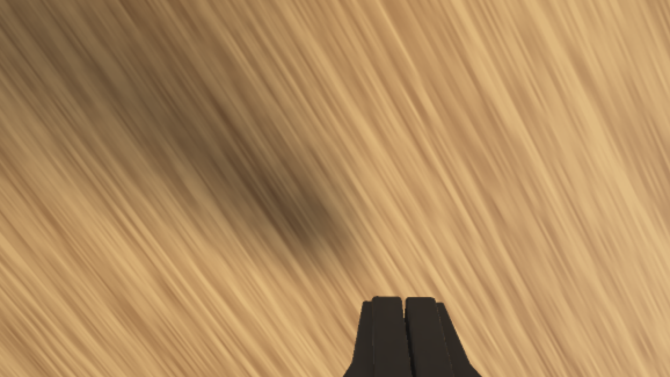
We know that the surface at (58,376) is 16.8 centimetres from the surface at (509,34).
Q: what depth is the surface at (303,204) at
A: about 14.8 centimetres
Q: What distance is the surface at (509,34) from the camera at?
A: about 13 centimetres
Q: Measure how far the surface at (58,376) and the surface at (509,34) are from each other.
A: 16.8 centimetres
